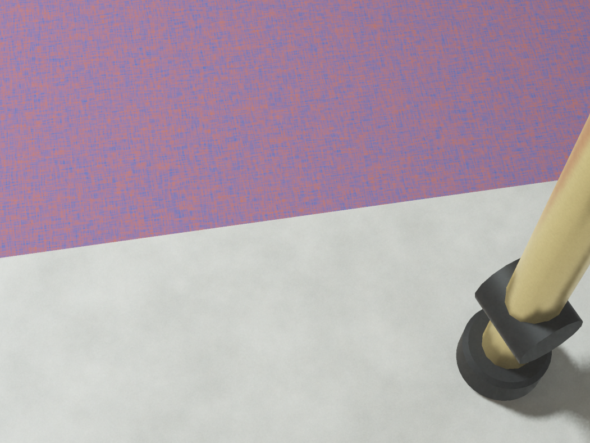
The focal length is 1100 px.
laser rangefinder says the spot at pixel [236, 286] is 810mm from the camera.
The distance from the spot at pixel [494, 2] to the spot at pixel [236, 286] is 1018mm.
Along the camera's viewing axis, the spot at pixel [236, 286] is 810mm out.
